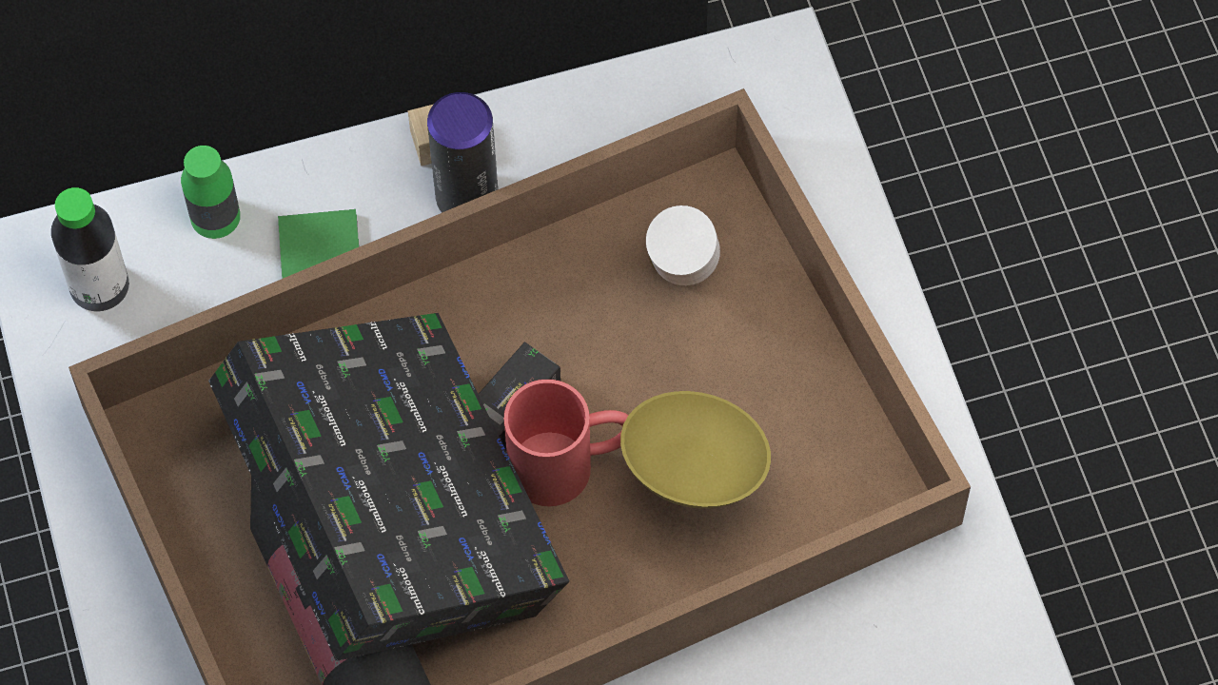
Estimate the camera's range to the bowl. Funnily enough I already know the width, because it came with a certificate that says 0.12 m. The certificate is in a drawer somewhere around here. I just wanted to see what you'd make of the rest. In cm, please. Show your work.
Physical span = 12.0 cm (from the question)
Opposite edges: (621, 431), (769, 468)
Span in the image = sqrt((769 - 621)^2 + (468 - 431)^2) = 153 px
Focal length ≈ 3270 px
Distance = focal length * physical span / span in the image = 3270 * 12.0 / 153 = 256.5 cm
